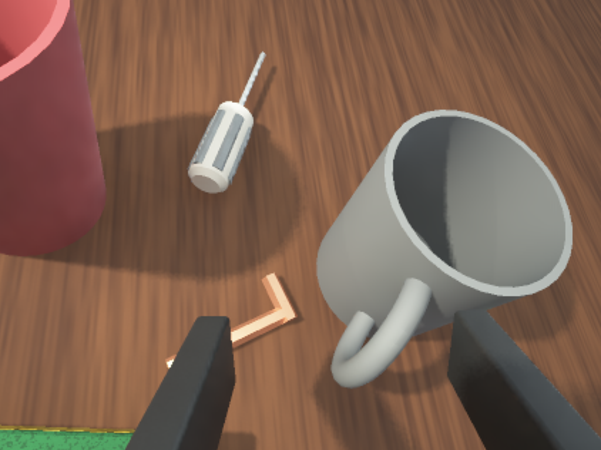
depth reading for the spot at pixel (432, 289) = 4.9 inches.
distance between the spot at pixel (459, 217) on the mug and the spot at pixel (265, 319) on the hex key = 4.4 inches.
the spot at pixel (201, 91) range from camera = 9.2 inches.
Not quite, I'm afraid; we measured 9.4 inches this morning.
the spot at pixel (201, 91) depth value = 9.4 inches.
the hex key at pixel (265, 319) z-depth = 7 inches.
